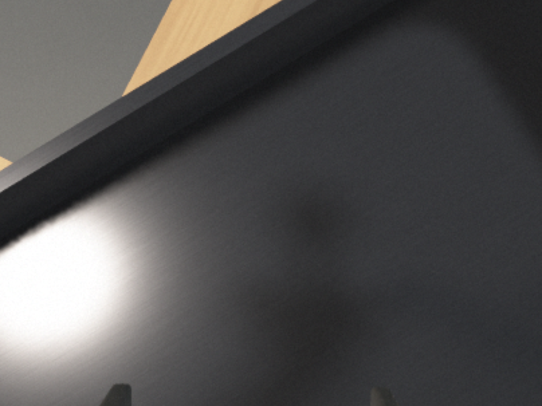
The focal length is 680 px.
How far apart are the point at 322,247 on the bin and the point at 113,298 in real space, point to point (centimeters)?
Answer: 8.4 centimetres
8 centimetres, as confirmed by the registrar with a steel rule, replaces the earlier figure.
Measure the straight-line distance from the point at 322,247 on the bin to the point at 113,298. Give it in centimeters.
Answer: 8 centimetres
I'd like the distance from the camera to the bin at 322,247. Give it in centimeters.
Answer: 25.1 centimetres
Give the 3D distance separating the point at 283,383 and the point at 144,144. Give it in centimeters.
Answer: 10.1 centimetres
